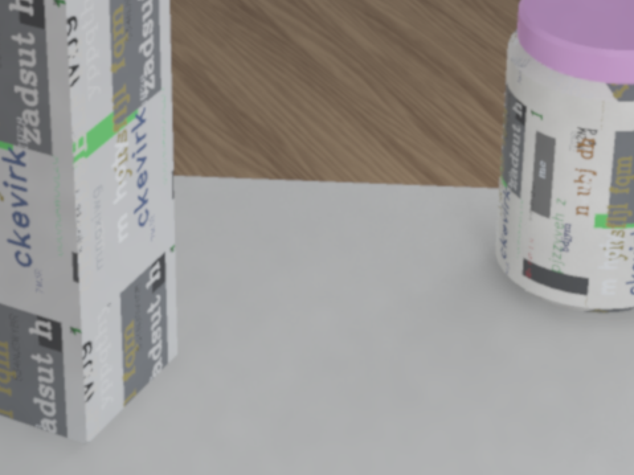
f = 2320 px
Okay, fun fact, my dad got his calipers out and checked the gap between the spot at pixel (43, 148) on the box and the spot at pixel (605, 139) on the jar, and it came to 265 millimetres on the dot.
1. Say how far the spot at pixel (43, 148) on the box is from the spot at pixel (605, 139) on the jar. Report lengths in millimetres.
265 millimetres
